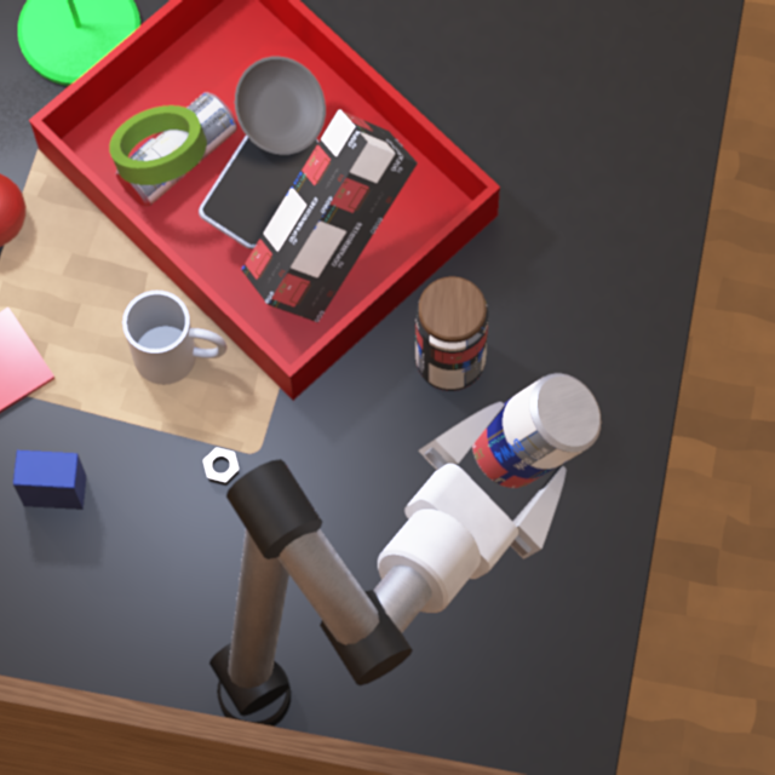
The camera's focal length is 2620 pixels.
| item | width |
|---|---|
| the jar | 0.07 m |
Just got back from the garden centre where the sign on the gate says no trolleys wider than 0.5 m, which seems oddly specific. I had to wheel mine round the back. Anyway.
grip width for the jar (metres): 0.07
